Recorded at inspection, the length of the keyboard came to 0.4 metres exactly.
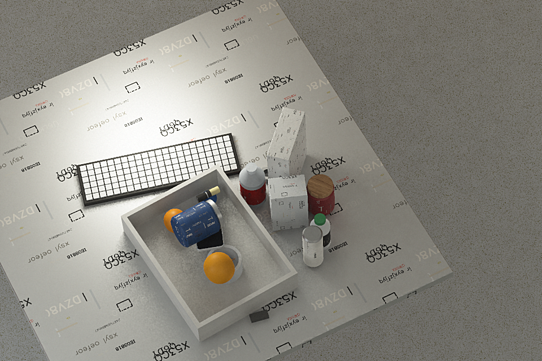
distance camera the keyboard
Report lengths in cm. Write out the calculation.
Real size = 40.0 cm (given)
Edge pixels: (80, 186), (236, 153)
Apparent size = √((236 - 80)² + (186 - 153)²) = 159 px
Focal length ≈ 1930 px
Depth = focal length · real size / apparent size = 1930 · 40.0 / 159 = 485.5 cm
